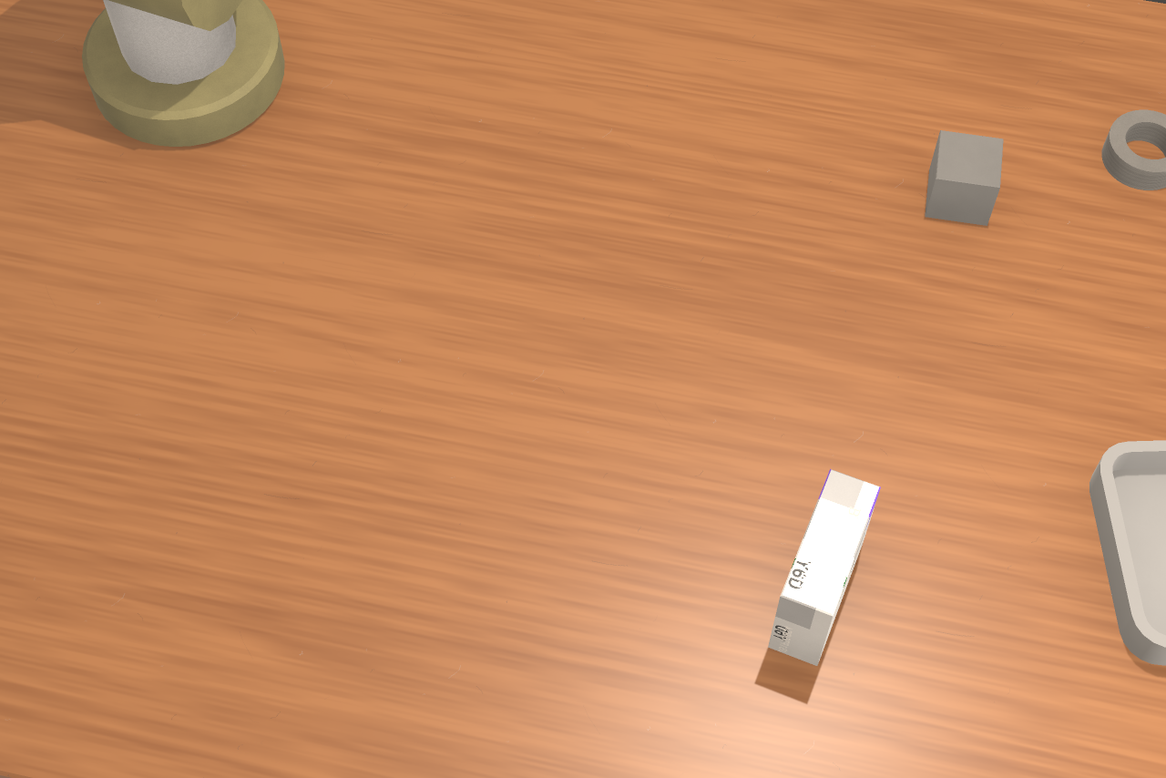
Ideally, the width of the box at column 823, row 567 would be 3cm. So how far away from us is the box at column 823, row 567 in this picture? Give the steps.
True span ≈ 3.0 cm
Endpoints: (795, 556), (849, 576)
Span in the image = √((849 − 795)² + (576 − 556)²) = 58 px
Focal length ≈ 1640 px
Depth = focal length × true span ÷ span in the image = 1640 × 3.0 ÷ 58 = 84.8 cm
